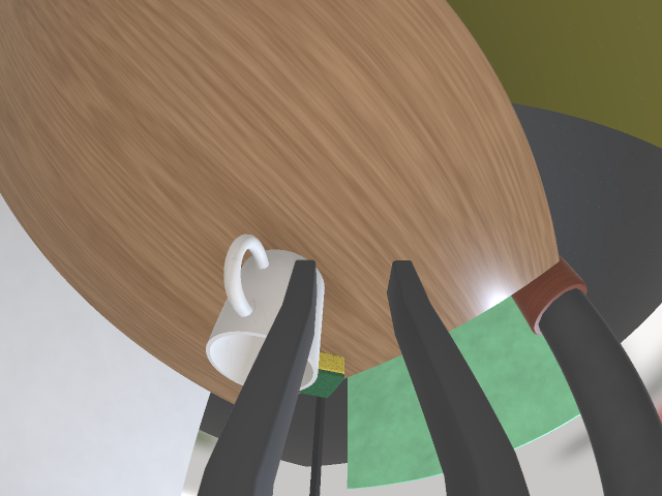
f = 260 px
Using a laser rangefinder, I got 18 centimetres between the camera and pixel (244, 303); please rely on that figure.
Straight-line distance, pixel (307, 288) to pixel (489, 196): 20.5 centimetres.
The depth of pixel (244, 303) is 18 centimetres.
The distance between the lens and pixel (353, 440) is 68.5 centimetres.
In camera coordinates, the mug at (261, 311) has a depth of 19.1 centimetres.
